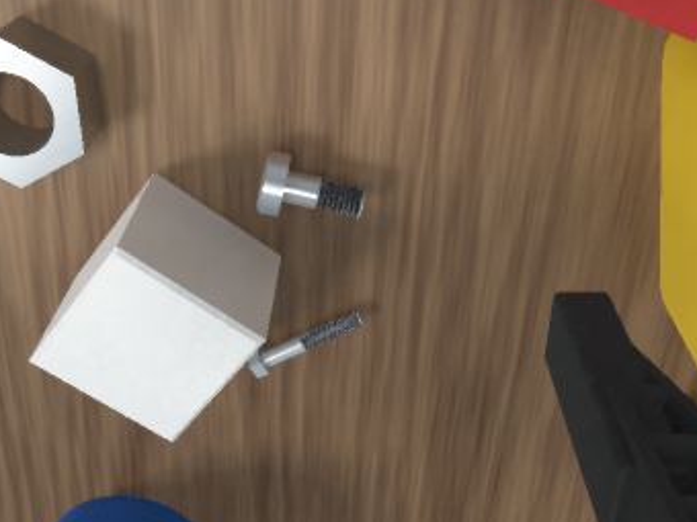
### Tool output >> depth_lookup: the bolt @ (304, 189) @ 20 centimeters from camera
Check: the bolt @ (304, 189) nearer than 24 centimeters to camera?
yes

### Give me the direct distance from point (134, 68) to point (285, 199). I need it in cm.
I get 5 centimeters.

